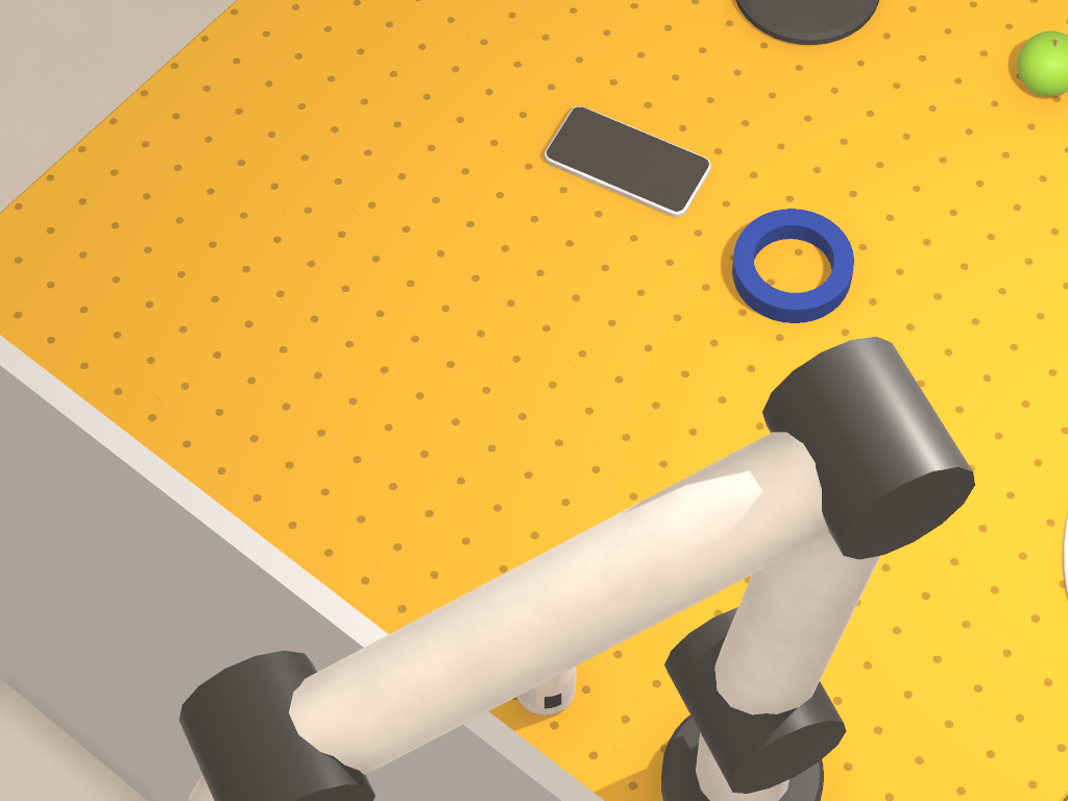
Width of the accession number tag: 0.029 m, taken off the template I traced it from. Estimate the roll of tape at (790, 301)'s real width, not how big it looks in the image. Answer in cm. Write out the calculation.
Depth ≈ 258.4 cm
Endpoints: (732, 265), (853, 265)
Size in the image = 853 − 732 = 121 px
Focal length ≈ 2750 px
Actual size = depth × size in the image / focal length = 258.4 × 121 / 2750 = 11.4 cm
